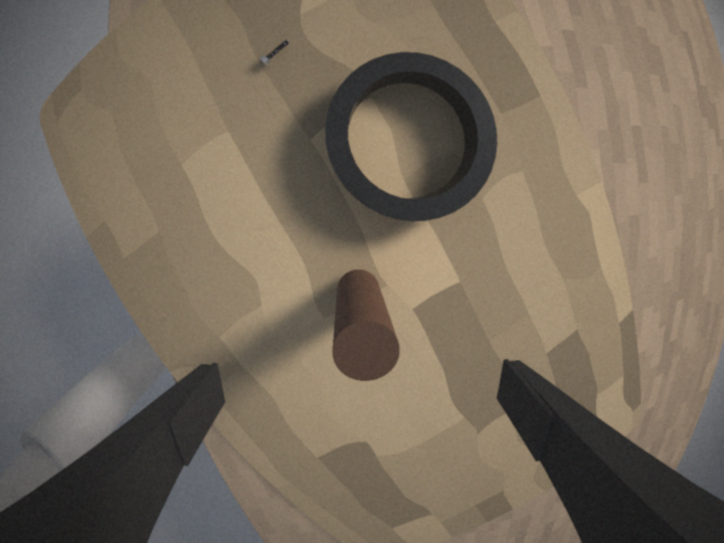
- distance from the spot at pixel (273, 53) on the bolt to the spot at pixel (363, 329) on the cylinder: 17.7 cm
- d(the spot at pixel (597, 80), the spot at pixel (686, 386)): 39.4 cm
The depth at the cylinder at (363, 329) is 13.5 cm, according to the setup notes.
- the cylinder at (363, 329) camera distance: 13.5 cm
